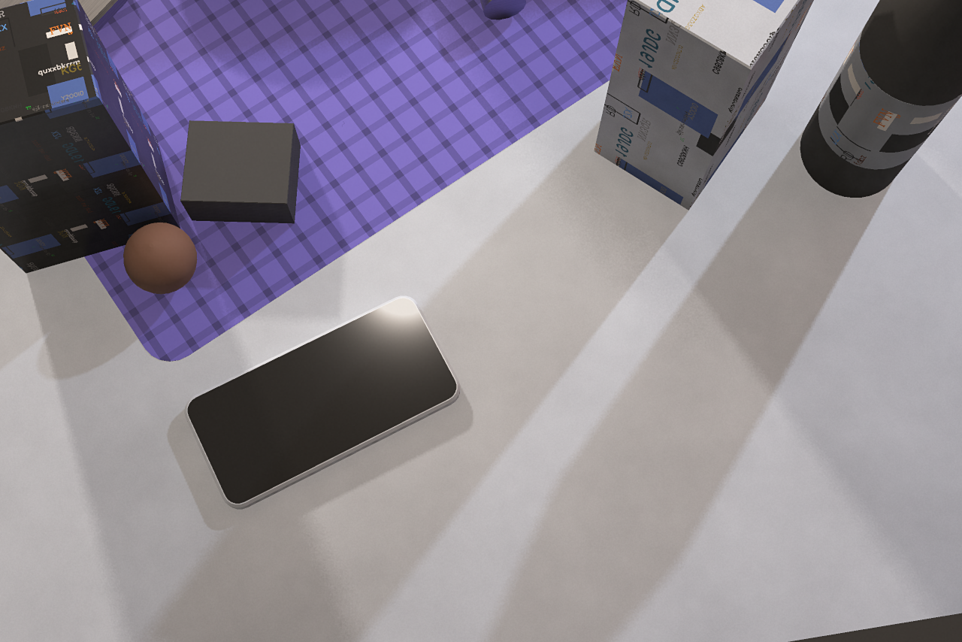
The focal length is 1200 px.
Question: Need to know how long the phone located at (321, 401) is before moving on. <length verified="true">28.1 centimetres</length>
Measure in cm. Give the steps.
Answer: Actual size = 28.1 cm (given)
So the length is 28.1 cm.
